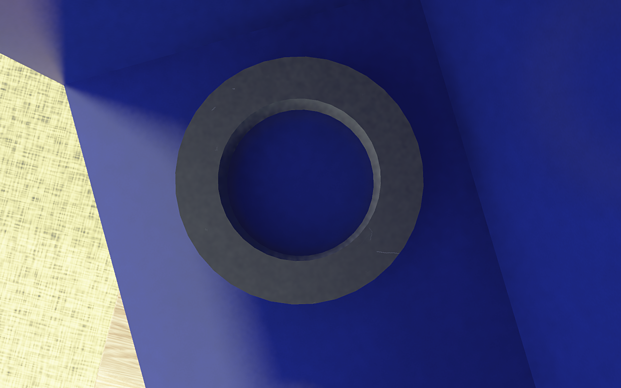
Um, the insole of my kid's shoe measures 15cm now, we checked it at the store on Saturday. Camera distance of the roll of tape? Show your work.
Actual size ≈ 11.5 cm
Edge pixels: (176, 184), (422, 176)
Apparent size = √((422 - 176)² + (184 - 176)²) = 246 px
Focal length ≈ 460 px
Distance = focal length × actual size / apparent size = 460 × 11.5 / 246 = 21.5 cm
